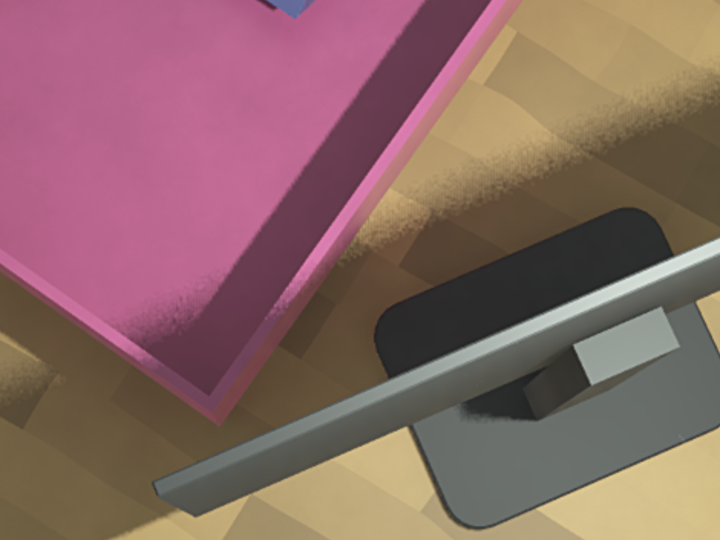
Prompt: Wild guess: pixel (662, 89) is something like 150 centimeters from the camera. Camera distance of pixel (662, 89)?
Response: 146.1 centimeters

